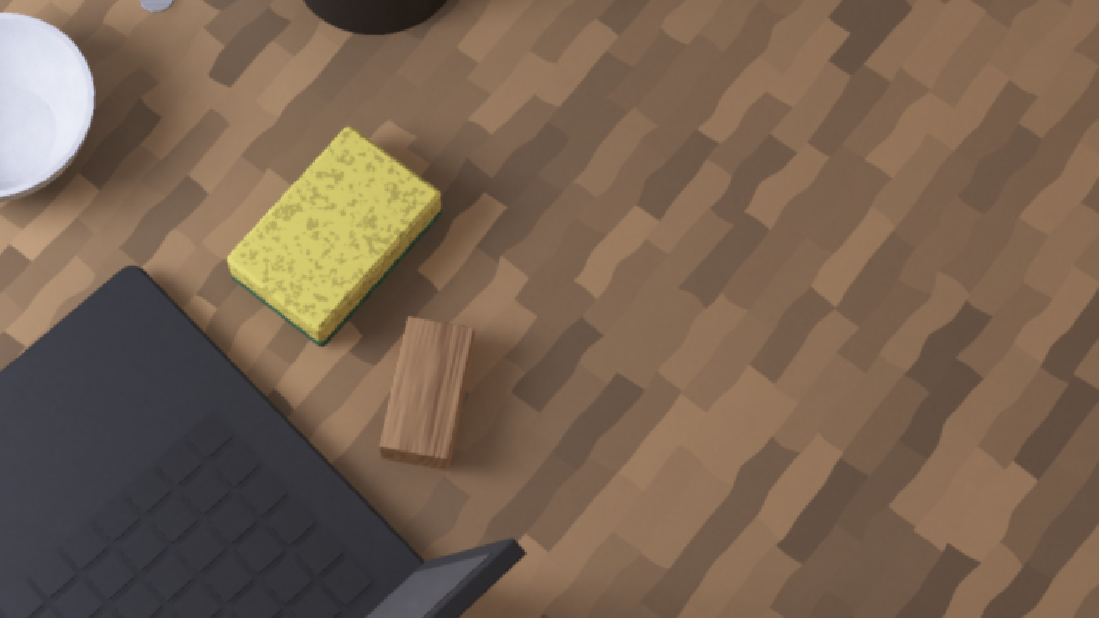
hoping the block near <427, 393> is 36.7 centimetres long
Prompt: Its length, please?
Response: 6.8 centimetres

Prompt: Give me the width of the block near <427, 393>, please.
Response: 3.3 centimetres

